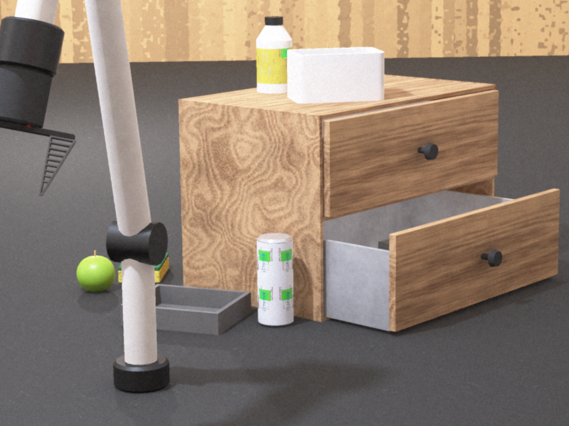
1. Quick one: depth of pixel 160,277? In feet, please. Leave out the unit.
8.3
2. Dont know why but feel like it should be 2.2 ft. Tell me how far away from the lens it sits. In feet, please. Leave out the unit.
8.3
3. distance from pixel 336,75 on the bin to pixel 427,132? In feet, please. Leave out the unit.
0.6
